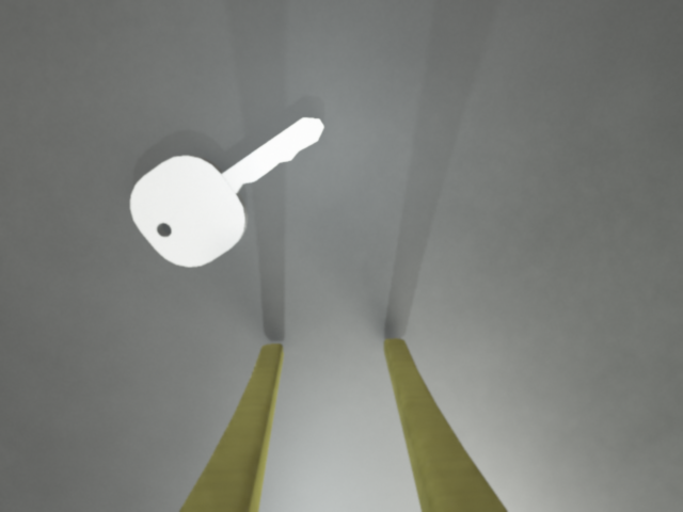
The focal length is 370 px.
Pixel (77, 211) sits 10 cm from the camera.
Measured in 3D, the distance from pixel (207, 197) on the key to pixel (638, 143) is 11 cm.
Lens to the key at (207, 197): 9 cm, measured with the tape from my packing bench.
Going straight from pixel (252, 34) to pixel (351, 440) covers 12 cm.
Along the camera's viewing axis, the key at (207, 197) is 9 cm out.
